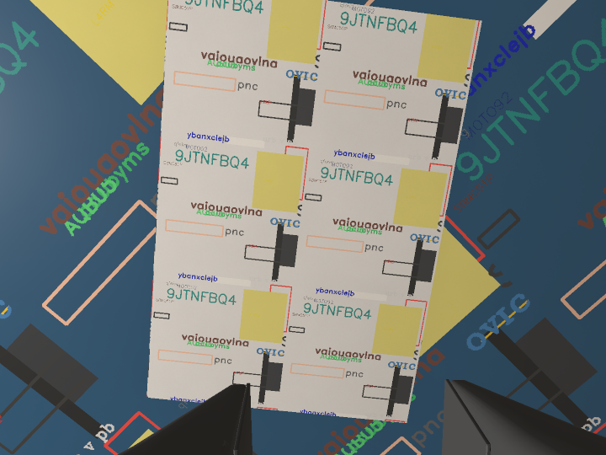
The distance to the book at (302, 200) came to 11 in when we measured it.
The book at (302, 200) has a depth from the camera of 11 in.
